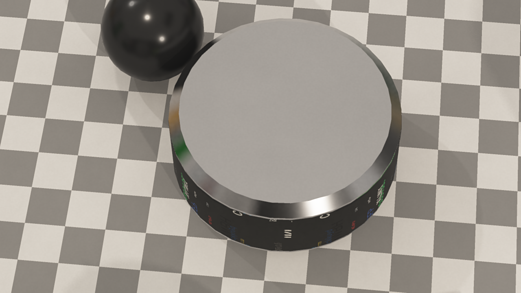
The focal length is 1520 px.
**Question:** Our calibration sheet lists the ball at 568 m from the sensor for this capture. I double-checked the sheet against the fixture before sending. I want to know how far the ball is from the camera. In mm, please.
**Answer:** Roughly 568 mm. The 568 m figure must have the wrong number or unit.

